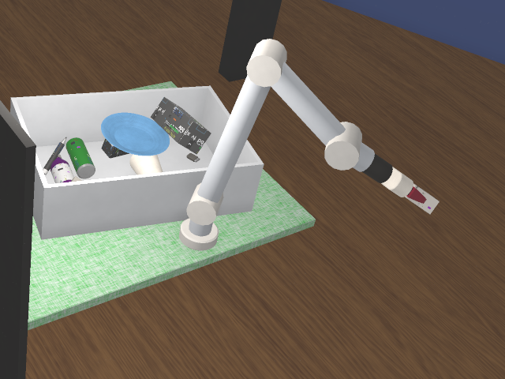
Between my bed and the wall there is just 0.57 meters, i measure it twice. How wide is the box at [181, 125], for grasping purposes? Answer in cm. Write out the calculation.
Depth ≈ 222.8 cm
Opposite edges: (171, 136), (189, 114)
Span in the image = √((189 − 171)² + (136 − 114)²) = 28 px
Focal length ≈ 810 px
Actual span = depth × span in the image ÷ focal length = 222.8 × 28 ÷ 810 = 7.7 cm
